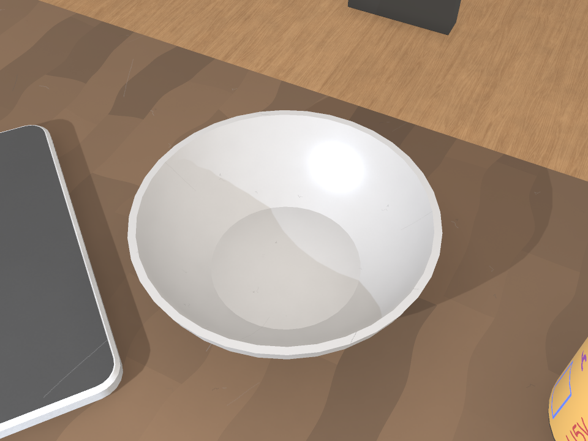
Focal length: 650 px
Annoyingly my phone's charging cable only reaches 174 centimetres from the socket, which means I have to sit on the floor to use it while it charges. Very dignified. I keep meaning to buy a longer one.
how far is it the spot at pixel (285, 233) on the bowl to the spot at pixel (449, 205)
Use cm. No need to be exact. 8
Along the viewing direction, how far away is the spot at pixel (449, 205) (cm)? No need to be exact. 30
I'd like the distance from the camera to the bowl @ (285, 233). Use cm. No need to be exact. 29
